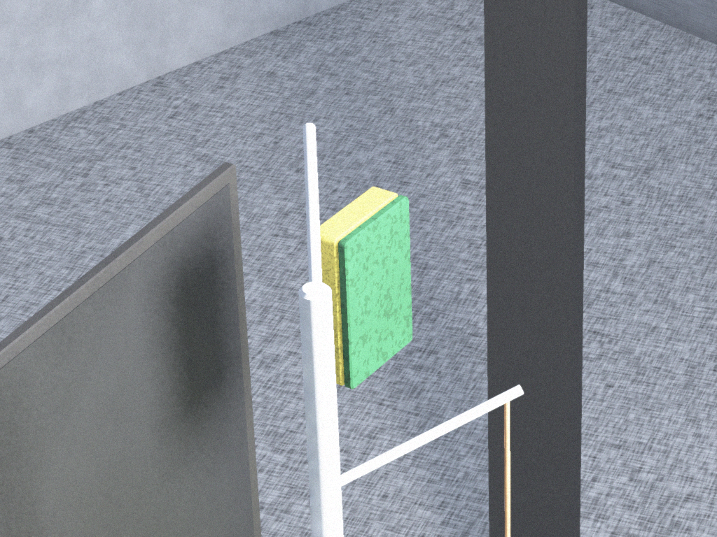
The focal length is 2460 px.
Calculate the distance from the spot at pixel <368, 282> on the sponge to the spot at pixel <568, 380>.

1.51 meters

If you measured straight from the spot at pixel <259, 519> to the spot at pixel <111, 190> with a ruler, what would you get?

2.65 meters

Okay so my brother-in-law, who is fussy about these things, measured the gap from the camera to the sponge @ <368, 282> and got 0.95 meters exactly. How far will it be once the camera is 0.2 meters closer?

0.75 meters

